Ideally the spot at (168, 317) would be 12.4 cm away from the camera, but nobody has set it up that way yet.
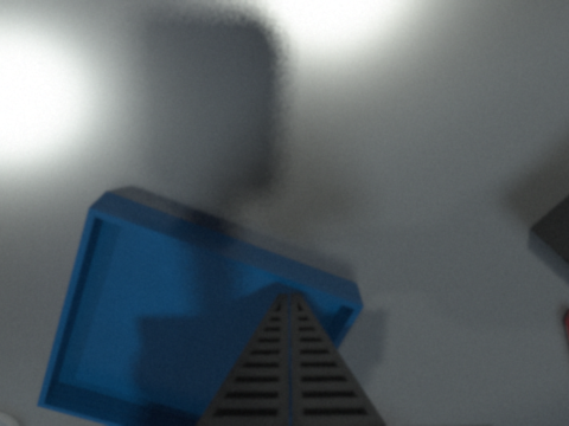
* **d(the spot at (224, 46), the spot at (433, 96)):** 6.7 cm
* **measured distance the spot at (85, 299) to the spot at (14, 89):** 7.9 cm
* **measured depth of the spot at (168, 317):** 16.6 cm
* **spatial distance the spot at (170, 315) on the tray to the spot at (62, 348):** 4.2 cm
